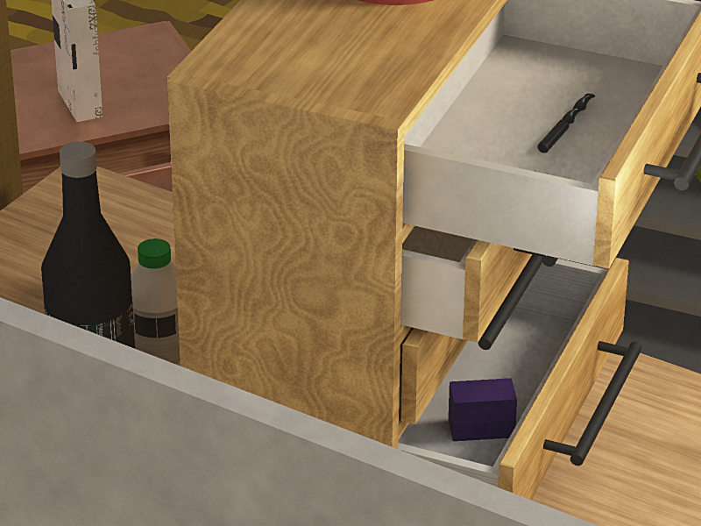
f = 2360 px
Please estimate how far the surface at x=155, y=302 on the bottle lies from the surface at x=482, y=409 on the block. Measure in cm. 37 centimetres
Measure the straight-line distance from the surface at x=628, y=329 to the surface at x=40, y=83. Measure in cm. 99 centimetres
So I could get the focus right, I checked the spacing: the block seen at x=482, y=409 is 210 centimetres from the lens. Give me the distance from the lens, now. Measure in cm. 210 centimetres
